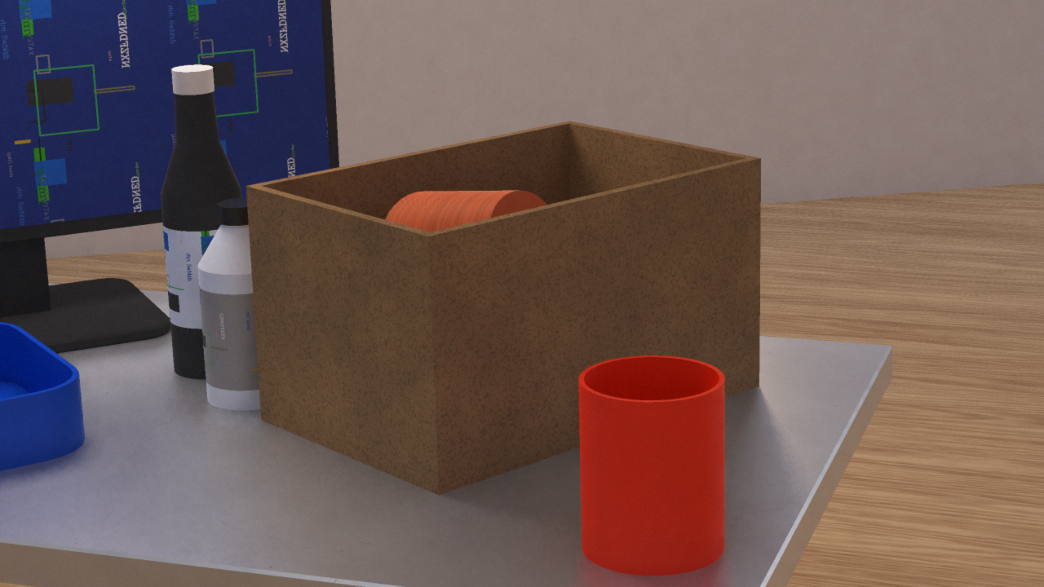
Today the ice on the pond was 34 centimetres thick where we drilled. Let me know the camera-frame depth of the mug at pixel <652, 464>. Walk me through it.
Real size ≈ 8.2 cm
Edge pixels: (580, 465), (723, 465)
Size in pixels = 723 - 580 = 143 px
Focal length ≈ 2030 px
Depth = focal length * real size / size in pixels = 2030 * 8.2 / 143 = 116.4 cm
